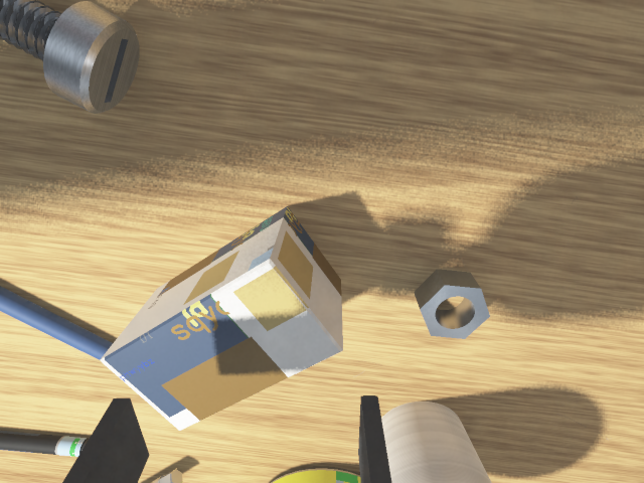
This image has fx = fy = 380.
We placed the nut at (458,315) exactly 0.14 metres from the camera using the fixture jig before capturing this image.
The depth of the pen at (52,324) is 0.146 metres.
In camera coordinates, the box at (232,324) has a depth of 0.101 metres.
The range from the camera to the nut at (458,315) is 0.14 metres.
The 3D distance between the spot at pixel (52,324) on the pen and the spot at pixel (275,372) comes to 0.099 metres.
